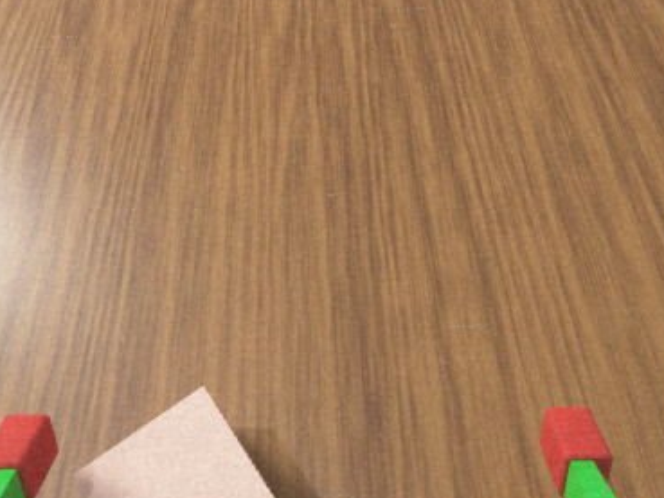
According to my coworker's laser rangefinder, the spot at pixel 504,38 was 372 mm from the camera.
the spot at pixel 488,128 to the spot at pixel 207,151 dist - 149 mm
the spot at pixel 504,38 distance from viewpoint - 372 mm
